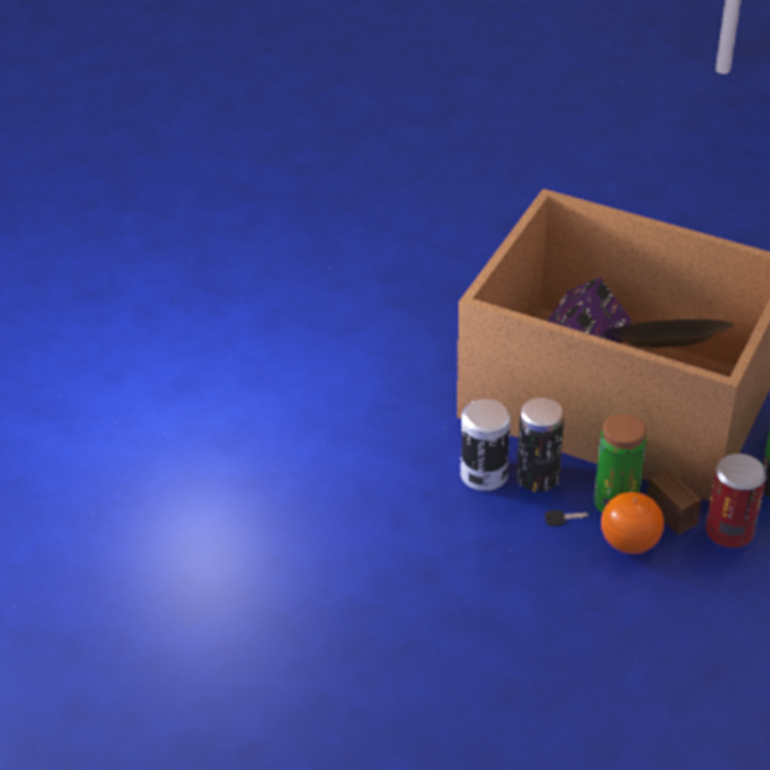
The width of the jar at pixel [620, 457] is 0.06m.
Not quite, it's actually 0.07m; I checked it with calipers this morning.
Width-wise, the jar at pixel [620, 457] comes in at 0.07m.
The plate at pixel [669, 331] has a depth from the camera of 2.79m.
